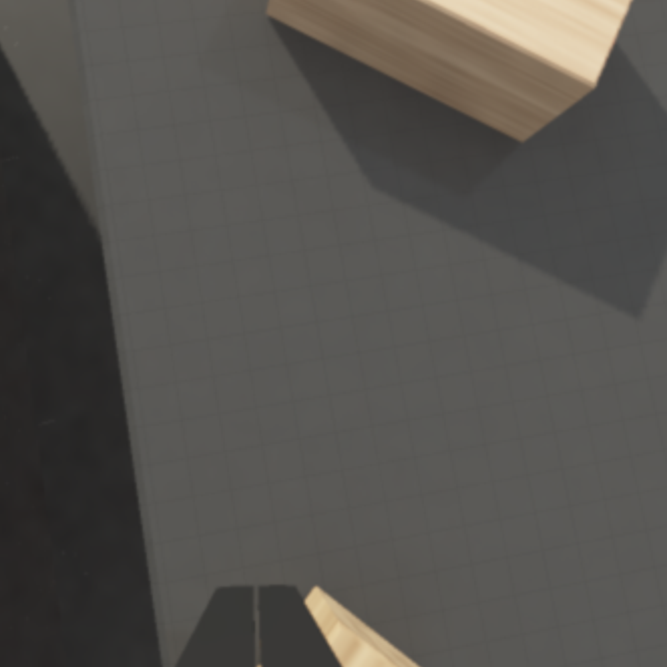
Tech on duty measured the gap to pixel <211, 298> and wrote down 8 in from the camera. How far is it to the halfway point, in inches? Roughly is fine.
That comes to 4 in.
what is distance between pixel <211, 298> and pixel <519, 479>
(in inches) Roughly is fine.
It comes to 4 in.
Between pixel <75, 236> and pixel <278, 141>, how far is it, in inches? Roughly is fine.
It comes to 40 in.
